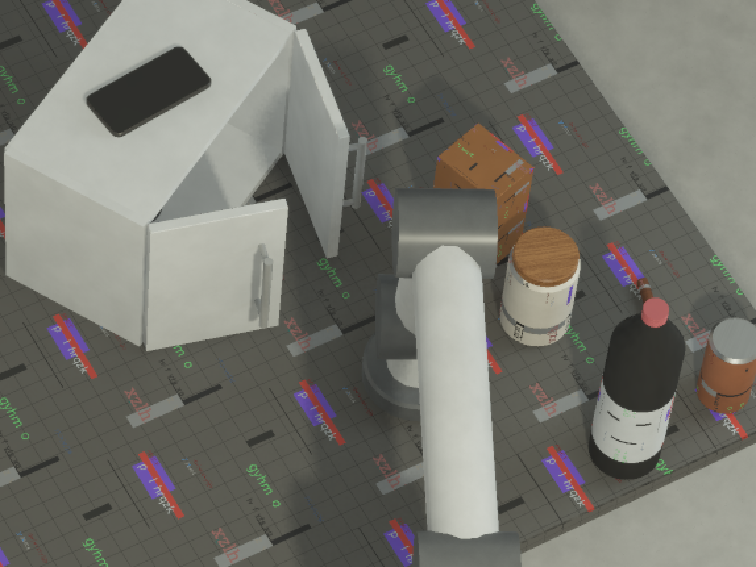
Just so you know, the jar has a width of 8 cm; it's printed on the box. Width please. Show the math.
Physical span = 8.0 cm (from the question)
So the width is 8.0 cm.
